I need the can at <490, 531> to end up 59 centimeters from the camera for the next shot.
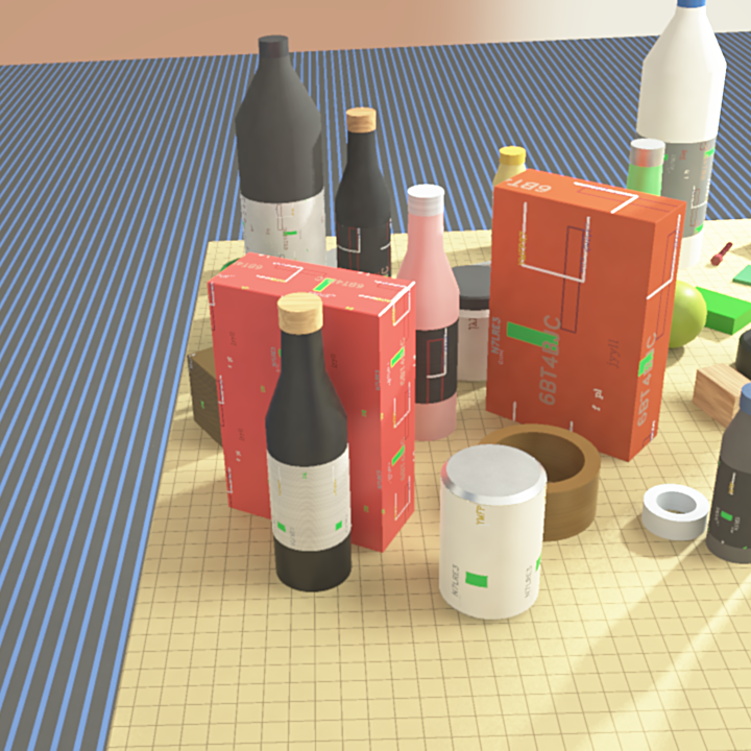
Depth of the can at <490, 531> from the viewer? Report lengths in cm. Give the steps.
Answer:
Actual size ≈ 12.7 cm
Edges: (491, 620), (493, 444)
Apparent size = √((493 - 491)² + (620 - 444)²) = 176 px
Focal length ≈ 1130 px
Depth = focal length × actual size / apparent size = 1130 × 12.7 / 176 = 81.5 cm
